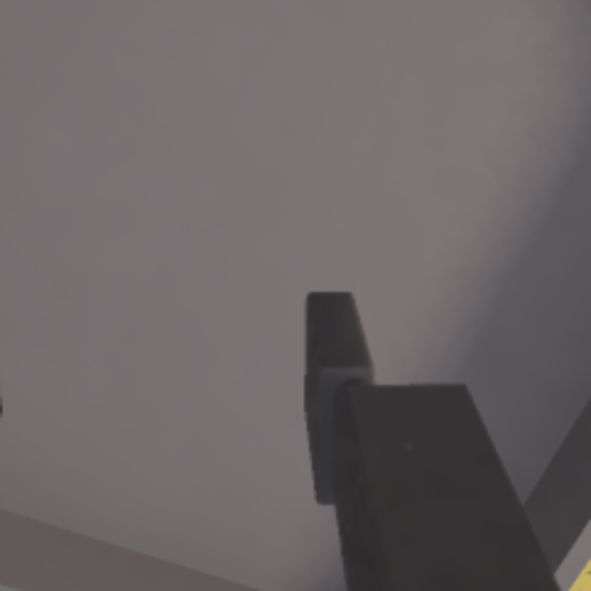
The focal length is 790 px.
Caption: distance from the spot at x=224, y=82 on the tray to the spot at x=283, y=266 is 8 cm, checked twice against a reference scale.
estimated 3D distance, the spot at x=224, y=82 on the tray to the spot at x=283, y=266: 8 cm
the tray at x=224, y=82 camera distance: 28.9 cm
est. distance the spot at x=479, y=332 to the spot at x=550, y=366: 3.6 cm
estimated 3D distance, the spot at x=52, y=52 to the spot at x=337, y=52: 10.7 cm
